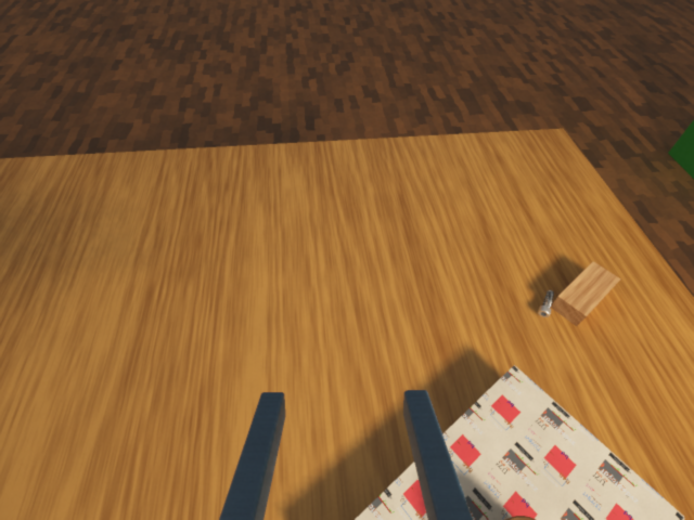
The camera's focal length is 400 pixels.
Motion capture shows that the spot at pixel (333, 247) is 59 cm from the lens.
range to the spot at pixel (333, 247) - 59 cm
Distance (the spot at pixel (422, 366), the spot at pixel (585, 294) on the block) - 23.4 cm
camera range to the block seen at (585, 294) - 51.4 cm
